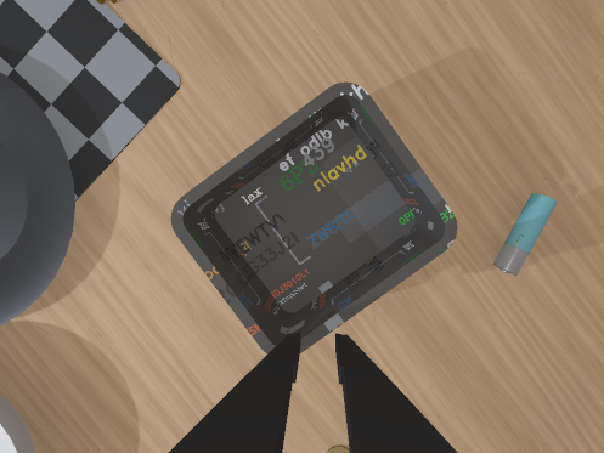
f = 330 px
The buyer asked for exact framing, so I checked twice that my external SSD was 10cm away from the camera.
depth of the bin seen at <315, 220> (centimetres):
20.5
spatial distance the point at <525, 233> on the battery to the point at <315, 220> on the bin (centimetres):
12.5
